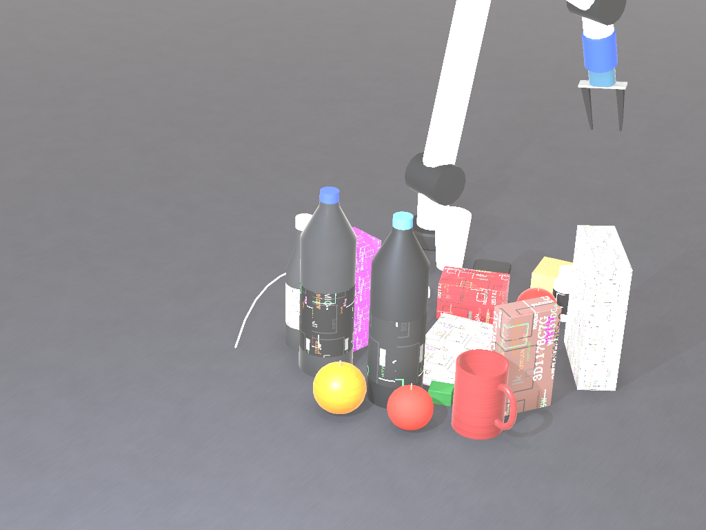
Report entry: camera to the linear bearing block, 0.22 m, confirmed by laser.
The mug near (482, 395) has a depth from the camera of 1.93 m.
